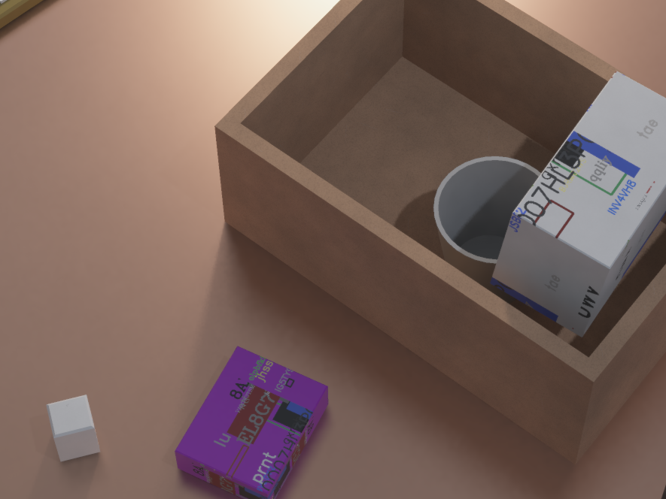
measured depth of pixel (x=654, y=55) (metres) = 1.49
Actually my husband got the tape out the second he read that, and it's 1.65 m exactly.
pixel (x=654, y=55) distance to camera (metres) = 1.65
